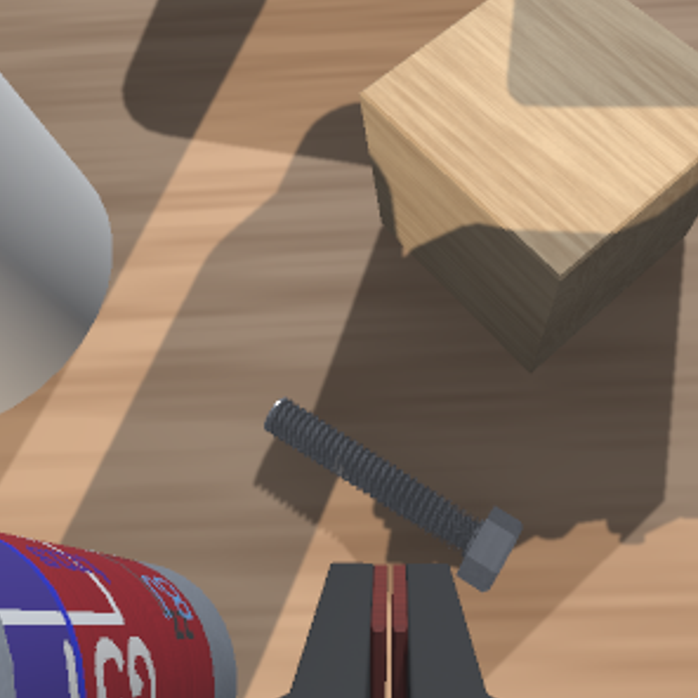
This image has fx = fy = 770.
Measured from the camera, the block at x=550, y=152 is 4.7 inches away.
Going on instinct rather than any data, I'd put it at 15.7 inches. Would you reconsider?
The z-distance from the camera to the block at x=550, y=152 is 4.7 inches.
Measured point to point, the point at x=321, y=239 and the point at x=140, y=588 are 3.4 inches apart.
